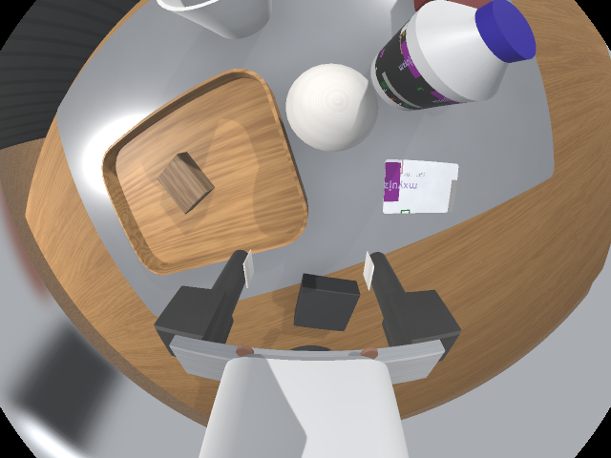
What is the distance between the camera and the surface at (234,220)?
8.4 inches
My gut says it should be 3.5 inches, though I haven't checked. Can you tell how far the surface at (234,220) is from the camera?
8.4 inches
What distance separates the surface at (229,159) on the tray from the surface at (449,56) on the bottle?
7.3 inches
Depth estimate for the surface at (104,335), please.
13.9 inches
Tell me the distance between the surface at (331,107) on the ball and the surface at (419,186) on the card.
5.2 inches
